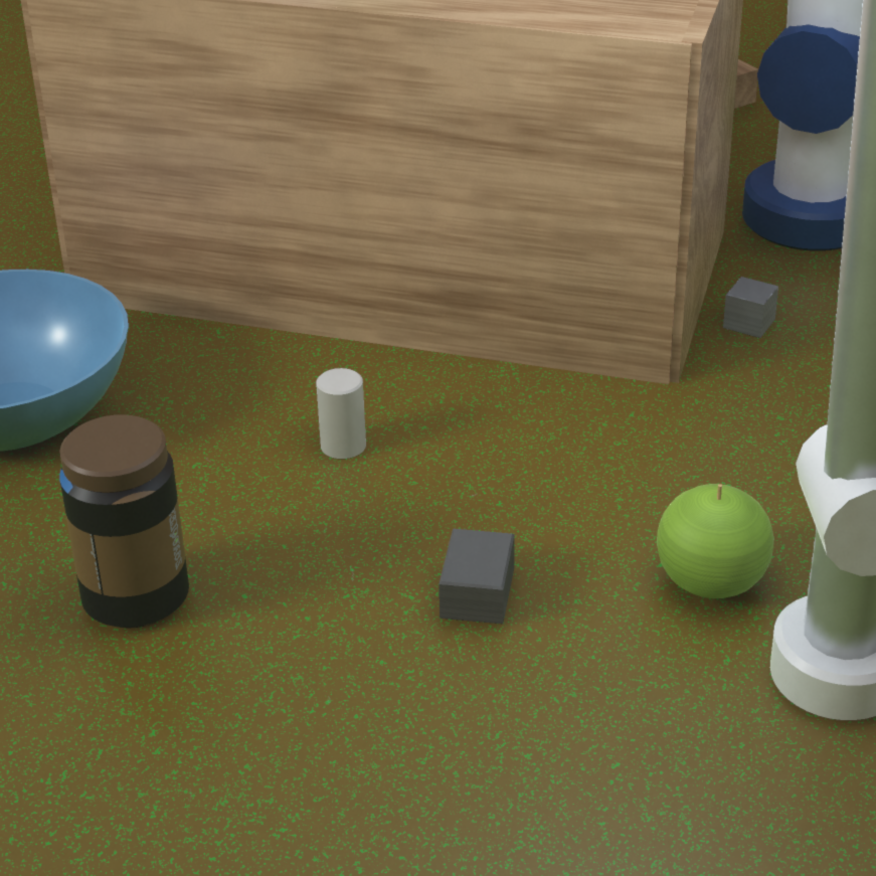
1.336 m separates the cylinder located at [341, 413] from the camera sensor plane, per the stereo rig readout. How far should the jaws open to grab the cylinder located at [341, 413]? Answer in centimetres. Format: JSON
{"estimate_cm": 3.4}

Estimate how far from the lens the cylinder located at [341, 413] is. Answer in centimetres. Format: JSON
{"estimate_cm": 133.6}

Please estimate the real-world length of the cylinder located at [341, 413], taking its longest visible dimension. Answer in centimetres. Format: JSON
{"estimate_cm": 7.1}

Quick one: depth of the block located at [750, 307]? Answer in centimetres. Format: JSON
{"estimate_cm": 149.8}

